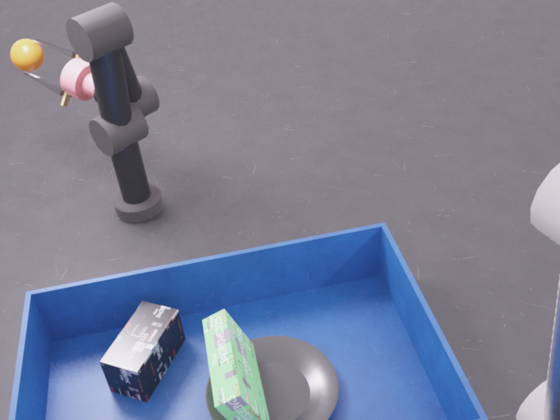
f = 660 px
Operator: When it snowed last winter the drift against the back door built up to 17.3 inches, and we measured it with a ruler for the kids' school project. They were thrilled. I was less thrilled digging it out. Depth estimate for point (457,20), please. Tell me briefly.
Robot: About 79.2 inches.
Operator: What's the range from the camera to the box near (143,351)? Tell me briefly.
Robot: Depth: 39.1 inches.
